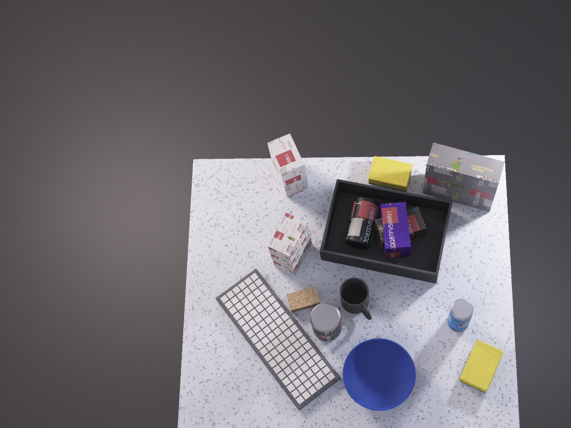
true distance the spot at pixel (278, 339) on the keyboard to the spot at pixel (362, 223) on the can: 0.36 metres
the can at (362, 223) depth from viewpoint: 2.49 metres
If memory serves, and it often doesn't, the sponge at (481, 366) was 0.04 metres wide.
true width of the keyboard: 0.13 metres
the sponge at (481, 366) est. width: 0.07 metres
